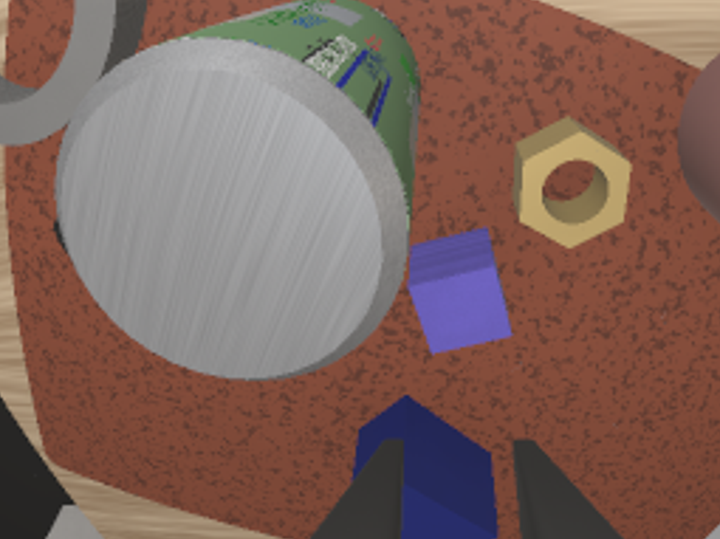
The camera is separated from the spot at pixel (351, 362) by 10 inches.
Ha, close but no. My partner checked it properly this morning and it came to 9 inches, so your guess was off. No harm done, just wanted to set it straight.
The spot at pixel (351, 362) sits 9 inches from the camera.
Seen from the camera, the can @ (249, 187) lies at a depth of 3 inches.
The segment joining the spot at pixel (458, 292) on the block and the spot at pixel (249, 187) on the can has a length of 4 inches.
